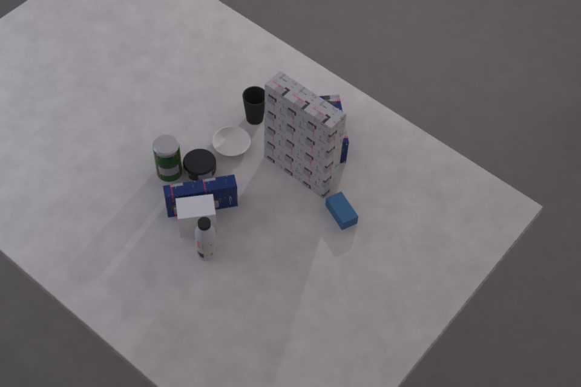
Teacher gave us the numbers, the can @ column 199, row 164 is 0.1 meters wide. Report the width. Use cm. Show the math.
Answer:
Physical span = 10.0 cm, as given
So the width is 10.0 cm.
